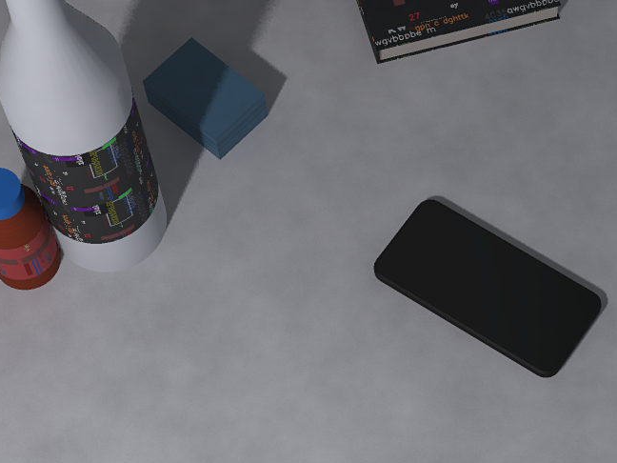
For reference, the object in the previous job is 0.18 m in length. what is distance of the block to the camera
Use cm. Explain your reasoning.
Real size ≈ 7.6 cm
Opposite edges: (162, 63), (249, 132)
Size in the image = sqrt((249 - 162)^2 + (132 - 63)^2) = 111 px
Focal length ≈ 1910 px
Distance from the camera = focal length * real size / size in the image = 1910 * 7.6 / 111 = 130.8 cm
